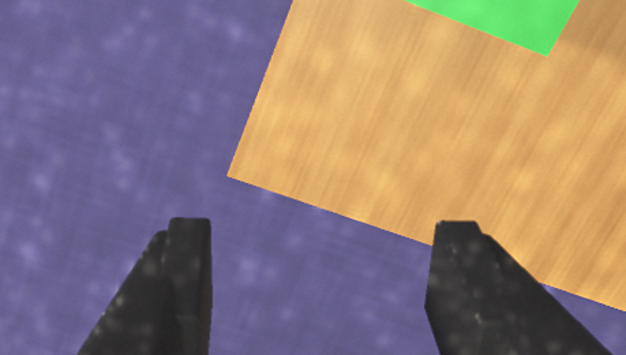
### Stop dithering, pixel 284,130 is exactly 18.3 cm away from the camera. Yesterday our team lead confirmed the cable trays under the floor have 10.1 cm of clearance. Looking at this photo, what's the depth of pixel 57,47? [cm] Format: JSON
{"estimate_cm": 17.2}

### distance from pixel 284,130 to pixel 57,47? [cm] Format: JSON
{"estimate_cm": 6.2}

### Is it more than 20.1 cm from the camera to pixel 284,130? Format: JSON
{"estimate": false}

